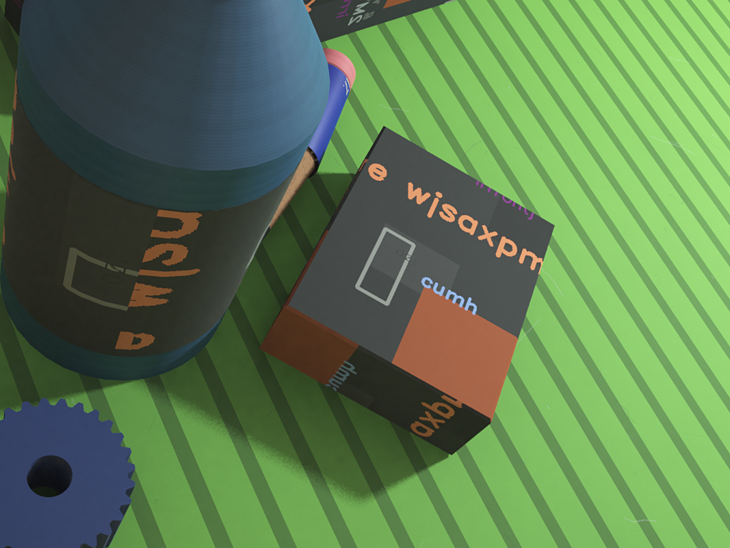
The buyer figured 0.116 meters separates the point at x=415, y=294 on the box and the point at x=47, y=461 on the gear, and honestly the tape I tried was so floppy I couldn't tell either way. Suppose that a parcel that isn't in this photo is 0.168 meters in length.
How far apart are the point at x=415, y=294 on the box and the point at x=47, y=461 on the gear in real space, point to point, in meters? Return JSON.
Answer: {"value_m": 0.111}
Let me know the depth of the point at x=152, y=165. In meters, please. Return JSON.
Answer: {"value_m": 0.171}
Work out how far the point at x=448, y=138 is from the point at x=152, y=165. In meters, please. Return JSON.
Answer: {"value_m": 0.191}
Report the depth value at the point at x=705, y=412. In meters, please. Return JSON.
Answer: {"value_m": 0.32}
